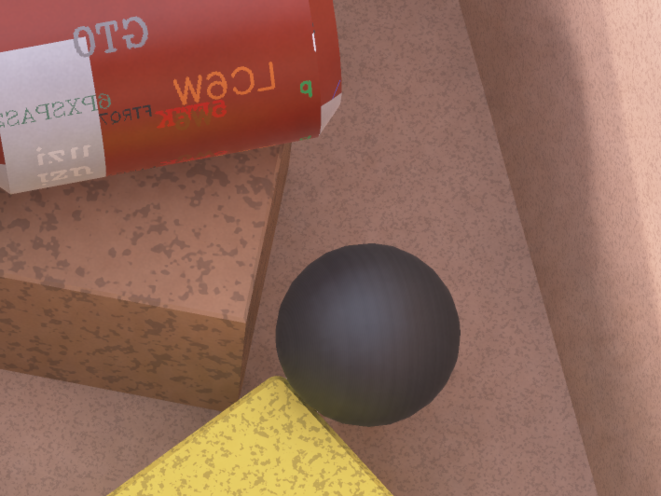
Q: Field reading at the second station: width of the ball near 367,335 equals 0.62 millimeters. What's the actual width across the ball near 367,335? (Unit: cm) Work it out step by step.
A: 0.62 millimeters can't be right, so I'll go by the picture.
Depth: about 71.2 cm
Edges: (277, 322), (458, 346)
Size in the image = sqrt((458 - 277)^2 + (346 - 322)^2) = 183 px
Focal length: about 3090 px
Actual size = depth * size in the image / focal length = 71.2 * 183 / 3090 = 4.2 cm
